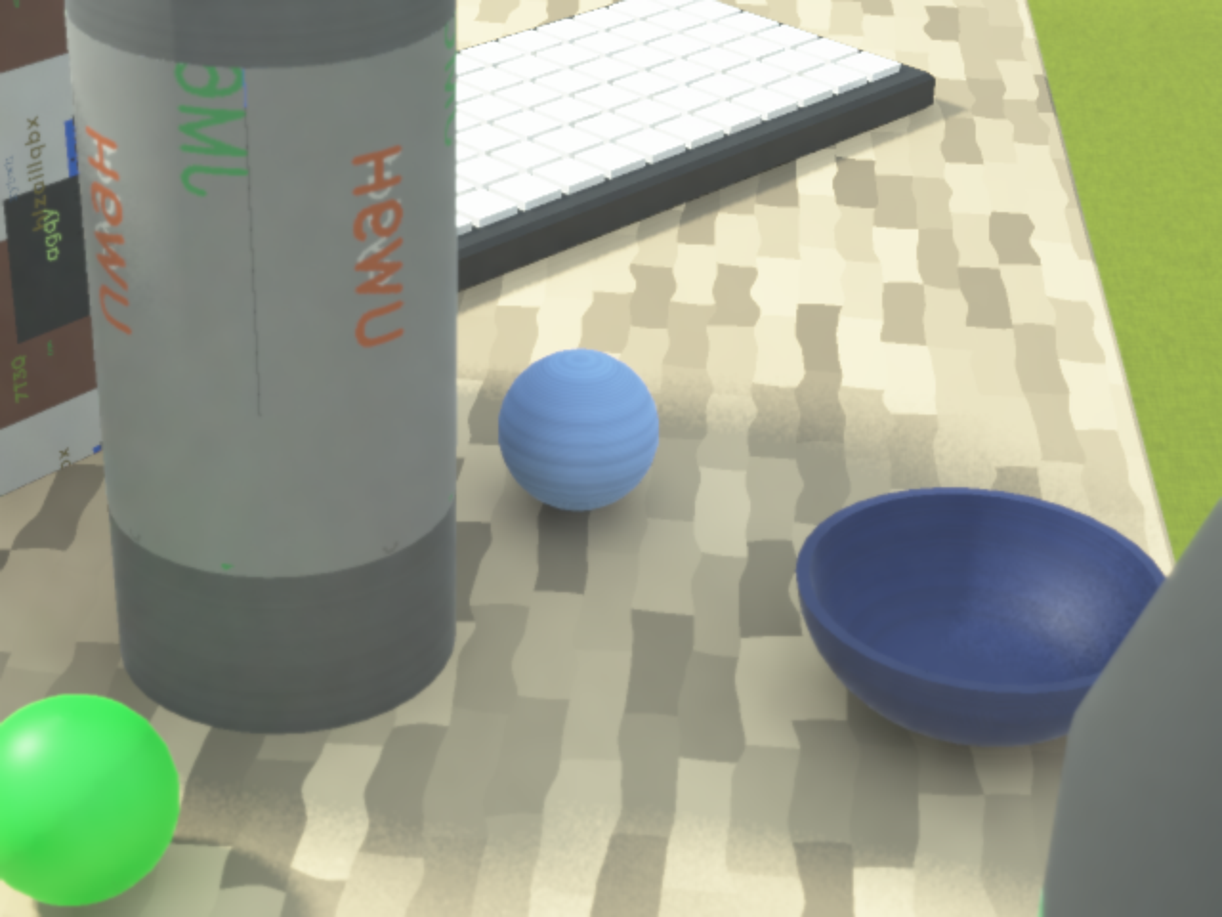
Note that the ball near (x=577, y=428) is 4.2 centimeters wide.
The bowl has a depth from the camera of 57.7 centimeters.
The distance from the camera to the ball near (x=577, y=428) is 59.8 centimeters.
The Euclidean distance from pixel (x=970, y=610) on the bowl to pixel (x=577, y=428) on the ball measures 11.1 centimeters.
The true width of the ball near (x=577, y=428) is 4.2 centimeters.
